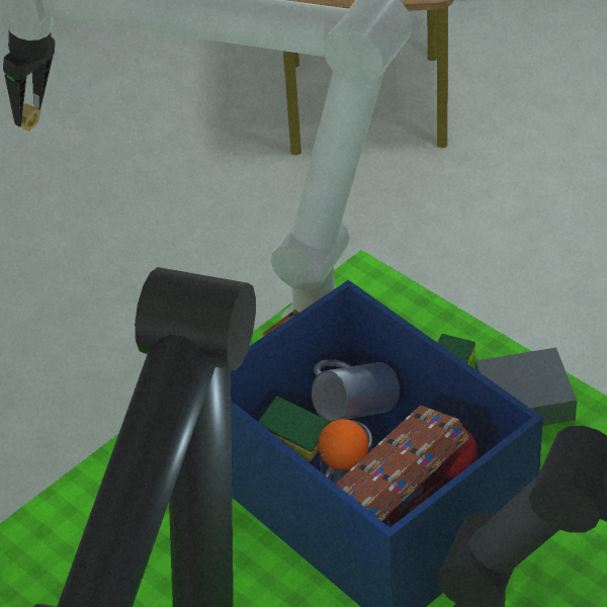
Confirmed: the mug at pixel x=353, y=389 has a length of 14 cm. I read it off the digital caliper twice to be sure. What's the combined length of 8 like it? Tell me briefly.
It works out to 112 cm.
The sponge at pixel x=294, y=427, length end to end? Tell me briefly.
10 cm end to end.
